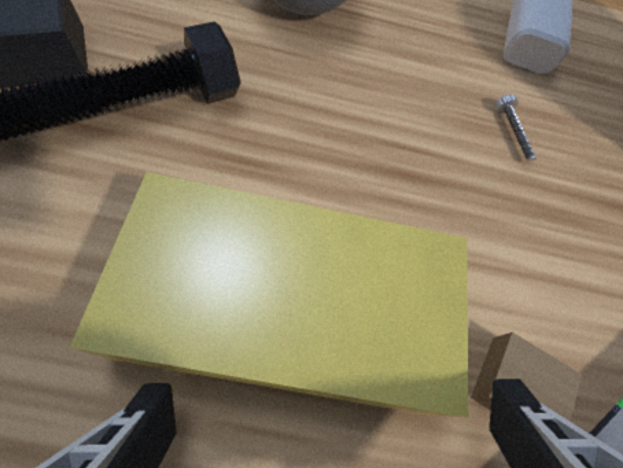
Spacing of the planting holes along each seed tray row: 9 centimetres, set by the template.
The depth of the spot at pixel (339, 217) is 12 centimetres.
